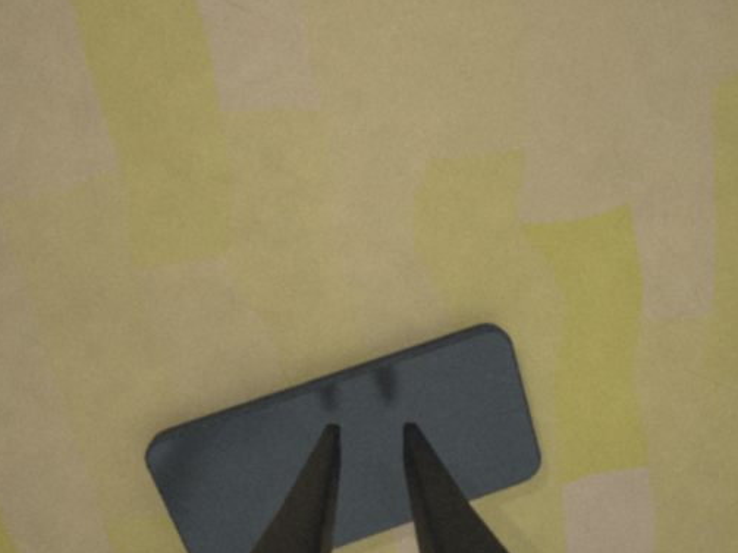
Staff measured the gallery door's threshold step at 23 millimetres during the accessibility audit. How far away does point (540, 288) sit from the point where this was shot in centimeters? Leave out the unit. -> 19.3
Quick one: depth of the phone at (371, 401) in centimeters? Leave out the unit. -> 18.6
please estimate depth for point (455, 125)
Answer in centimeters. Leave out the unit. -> 17.7
